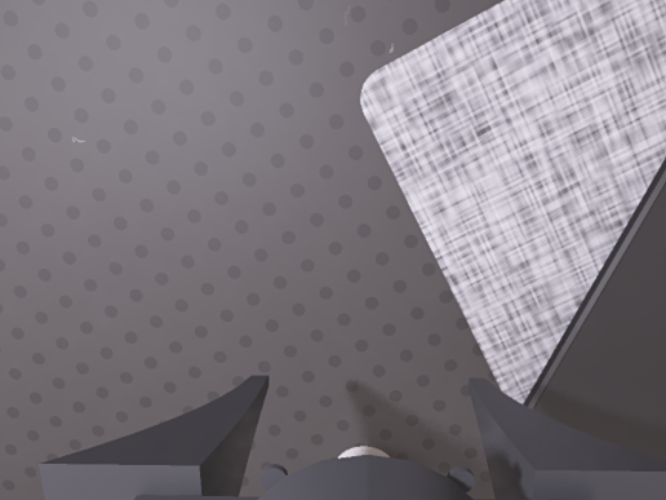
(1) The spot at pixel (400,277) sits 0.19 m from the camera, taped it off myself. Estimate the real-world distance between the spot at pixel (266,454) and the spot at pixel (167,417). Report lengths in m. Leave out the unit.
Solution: 0.04
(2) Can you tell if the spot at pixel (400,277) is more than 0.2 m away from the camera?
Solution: No
